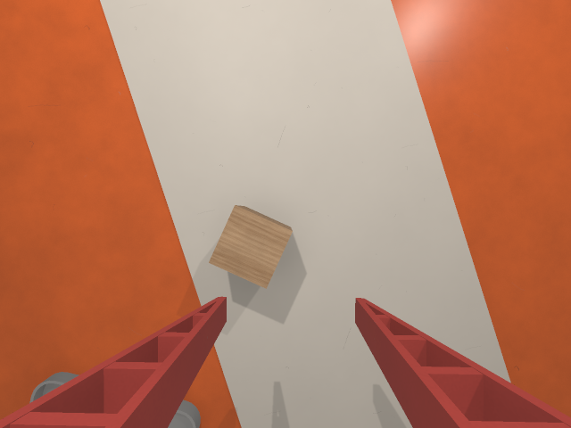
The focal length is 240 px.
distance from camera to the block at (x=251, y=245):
0.198 m
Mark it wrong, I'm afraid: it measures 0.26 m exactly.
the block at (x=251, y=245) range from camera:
0.26 m
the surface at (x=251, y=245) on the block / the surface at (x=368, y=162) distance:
0.192 m
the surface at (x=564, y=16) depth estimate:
0.329 m
